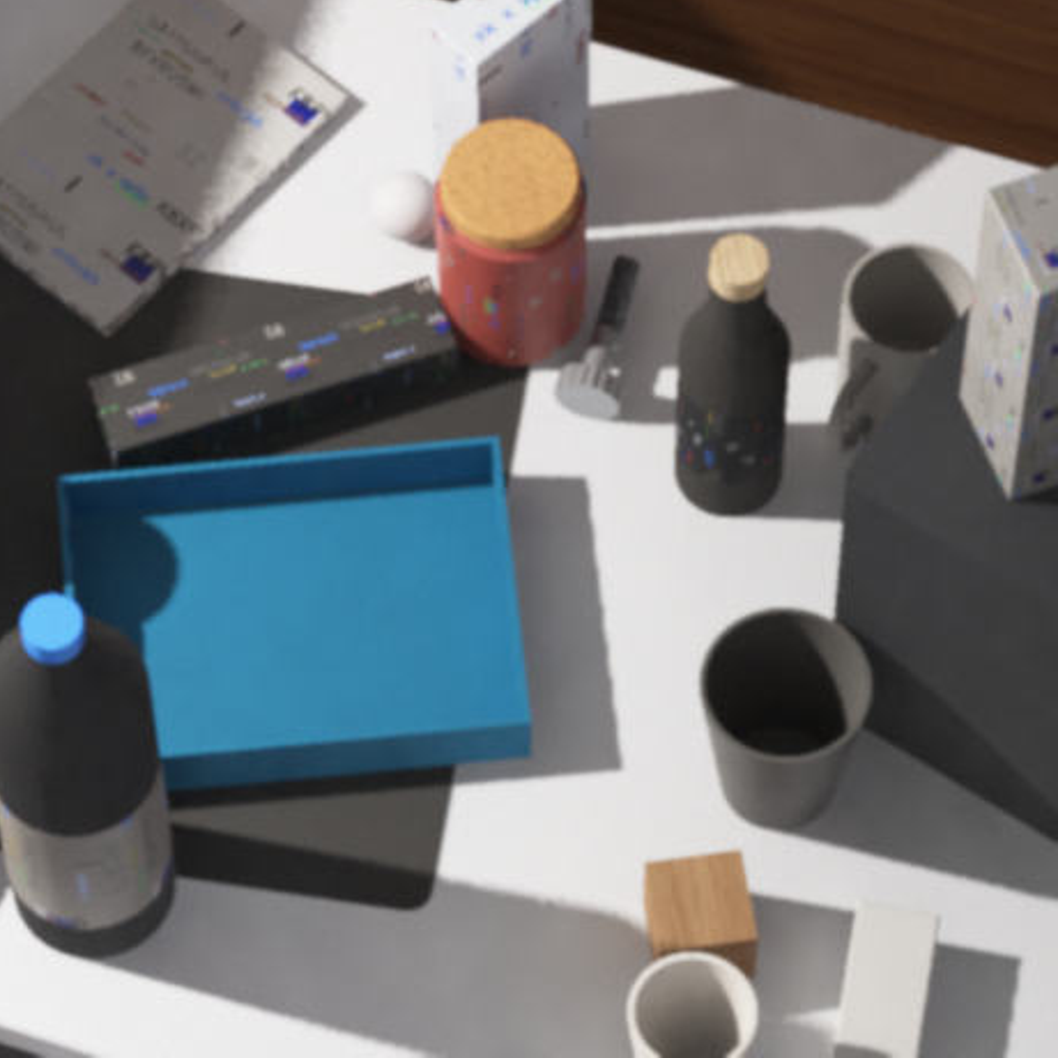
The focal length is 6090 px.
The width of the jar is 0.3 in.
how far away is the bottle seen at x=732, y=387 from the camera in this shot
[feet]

Approx. 10.6 feet.

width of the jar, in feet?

0.3 in can't be right. It looks like about 0.3 feet.

